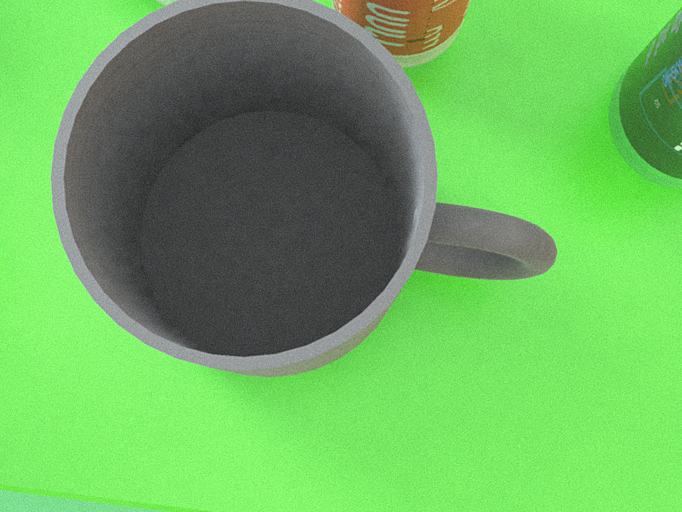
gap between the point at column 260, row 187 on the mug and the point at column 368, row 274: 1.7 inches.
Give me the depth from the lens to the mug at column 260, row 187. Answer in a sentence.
The depth is 14.9 inches.
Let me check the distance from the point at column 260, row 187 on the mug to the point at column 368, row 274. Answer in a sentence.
It comes to 1.7 inches.
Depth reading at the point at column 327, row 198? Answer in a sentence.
That's 14.9 inches.
